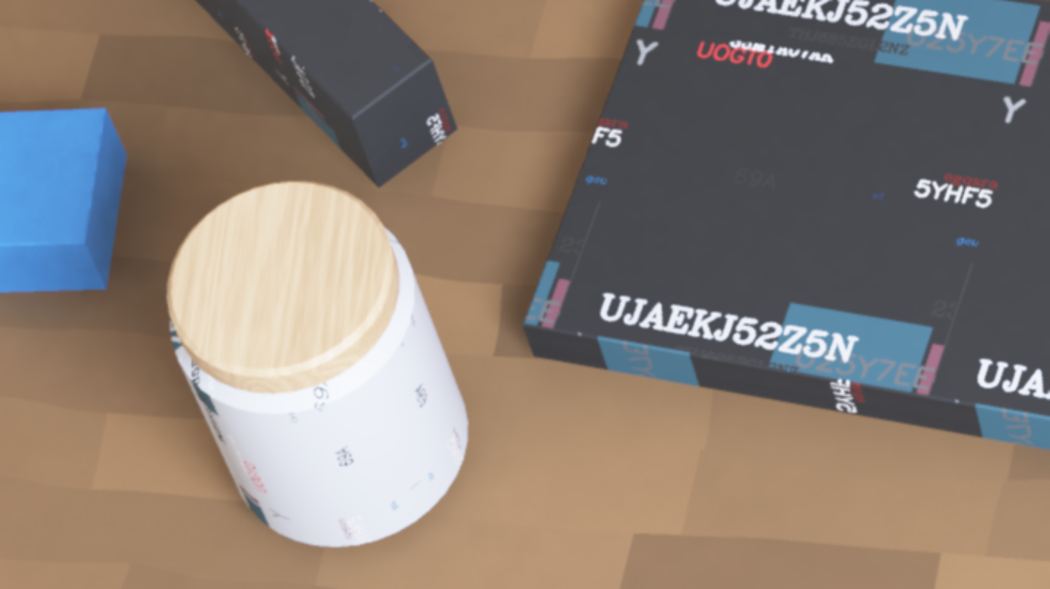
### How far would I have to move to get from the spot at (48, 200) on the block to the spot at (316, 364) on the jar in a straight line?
20 centimetres

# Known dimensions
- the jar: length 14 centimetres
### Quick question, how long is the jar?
14 centimetres

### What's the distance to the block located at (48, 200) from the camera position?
209 centimetres

